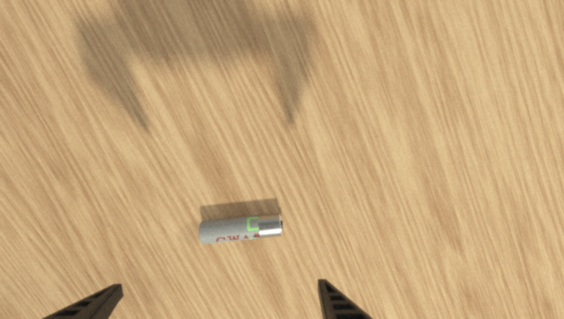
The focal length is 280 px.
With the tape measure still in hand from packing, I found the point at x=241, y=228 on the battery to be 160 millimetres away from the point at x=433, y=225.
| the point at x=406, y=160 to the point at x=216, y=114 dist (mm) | 154 |
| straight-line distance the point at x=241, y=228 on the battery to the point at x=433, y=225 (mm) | 160 |
